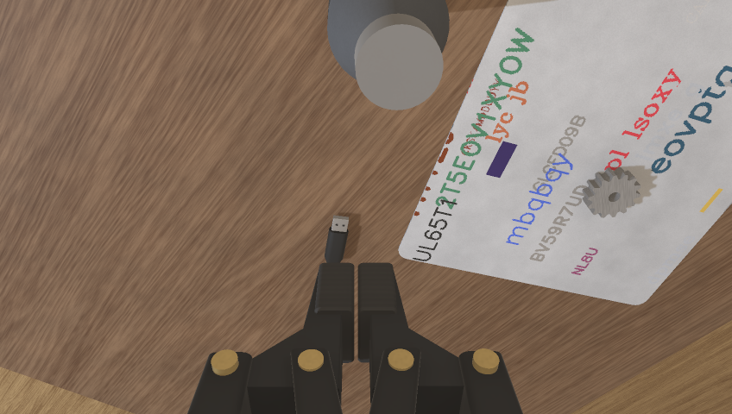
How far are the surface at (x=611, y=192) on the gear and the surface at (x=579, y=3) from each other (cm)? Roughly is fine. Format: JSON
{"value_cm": 14}
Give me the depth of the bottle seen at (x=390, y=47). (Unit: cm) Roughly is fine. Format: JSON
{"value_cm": 17}
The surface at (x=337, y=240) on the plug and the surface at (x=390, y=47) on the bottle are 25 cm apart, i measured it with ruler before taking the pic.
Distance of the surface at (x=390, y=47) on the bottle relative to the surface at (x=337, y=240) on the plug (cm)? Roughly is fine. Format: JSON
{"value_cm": 25}
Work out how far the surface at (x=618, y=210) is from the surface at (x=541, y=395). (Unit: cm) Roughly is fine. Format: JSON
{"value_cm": 27}
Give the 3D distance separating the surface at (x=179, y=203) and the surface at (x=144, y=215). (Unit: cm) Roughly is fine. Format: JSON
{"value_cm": 3}
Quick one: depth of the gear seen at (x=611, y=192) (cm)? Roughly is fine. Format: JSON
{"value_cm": 39}
